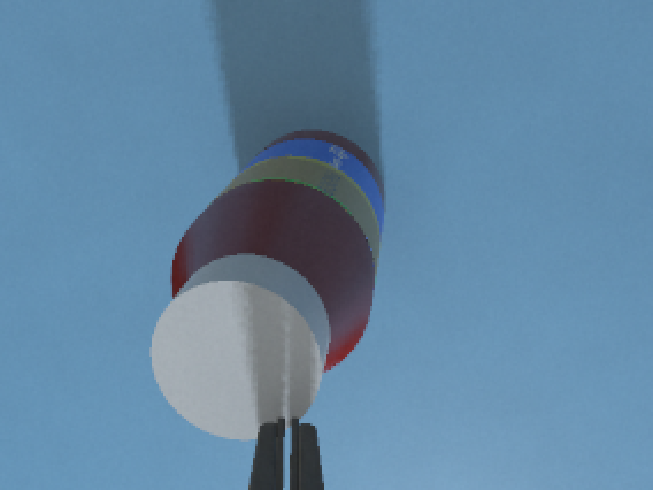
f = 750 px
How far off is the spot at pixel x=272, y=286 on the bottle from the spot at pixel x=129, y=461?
Straight line: 16.7 cm.

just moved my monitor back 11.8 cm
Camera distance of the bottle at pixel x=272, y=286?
12.6 cm, roughly.

